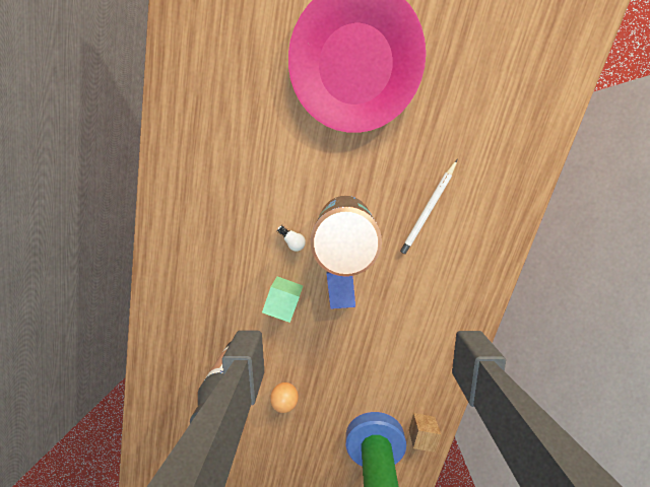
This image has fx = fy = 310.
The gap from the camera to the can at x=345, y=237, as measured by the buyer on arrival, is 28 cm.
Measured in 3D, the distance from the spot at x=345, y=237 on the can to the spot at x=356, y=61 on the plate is 21.4 cm.
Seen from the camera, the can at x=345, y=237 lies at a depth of 28 cm.
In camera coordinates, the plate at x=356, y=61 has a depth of 35 cm.
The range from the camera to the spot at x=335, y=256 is 28.5 cm.
